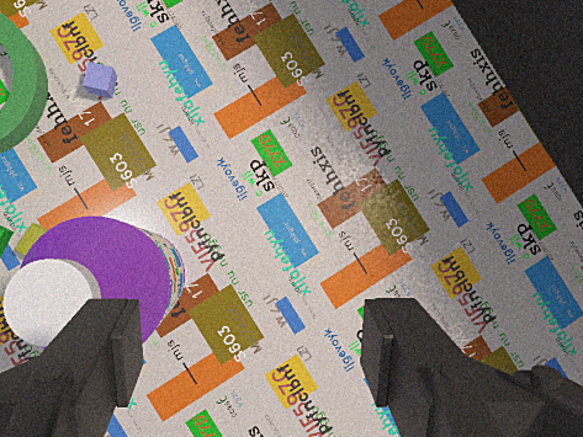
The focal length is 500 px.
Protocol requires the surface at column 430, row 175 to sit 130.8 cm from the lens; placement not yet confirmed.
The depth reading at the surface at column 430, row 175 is 40.6 cm.
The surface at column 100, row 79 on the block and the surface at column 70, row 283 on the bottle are 23.4 cm apart.
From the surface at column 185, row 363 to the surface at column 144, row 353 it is 3.1 cm.
